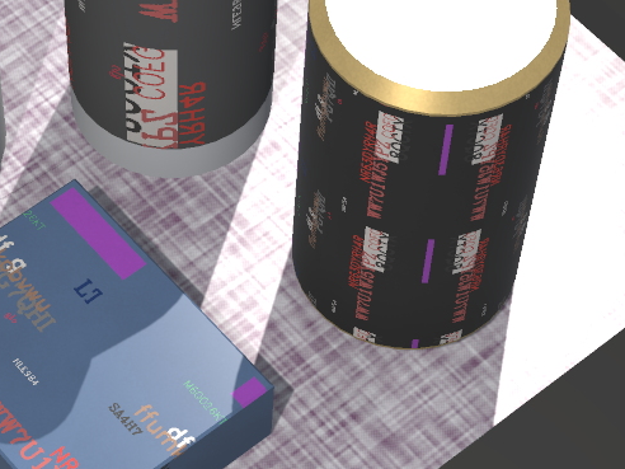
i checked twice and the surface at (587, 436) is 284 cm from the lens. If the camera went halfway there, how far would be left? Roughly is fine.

142 cm

